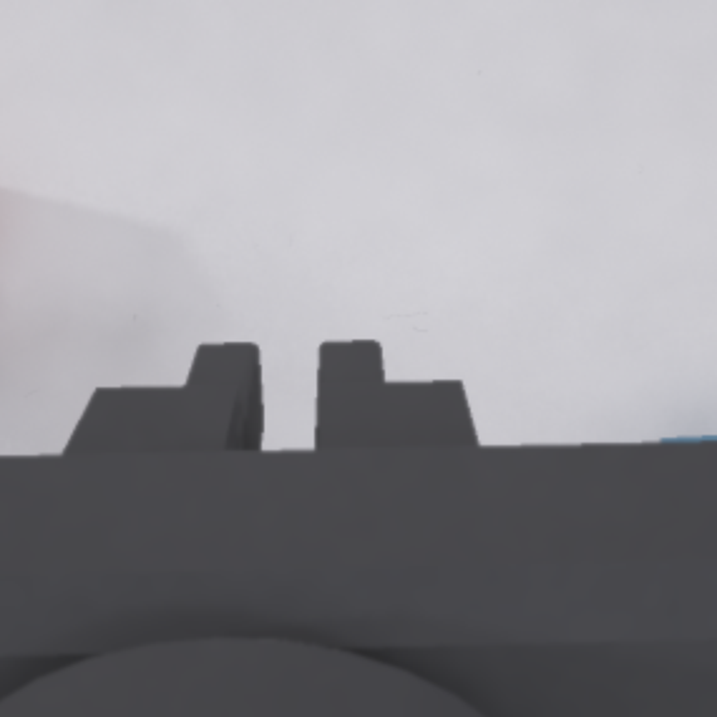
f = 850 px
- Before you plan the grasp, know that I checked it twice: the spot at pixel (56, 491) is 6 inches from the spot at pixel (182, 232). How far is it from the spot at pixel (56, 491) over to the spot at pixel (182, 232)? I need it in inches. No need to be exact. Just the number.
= 6
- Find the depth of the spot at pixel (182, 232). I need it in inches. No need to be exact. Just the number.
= 9
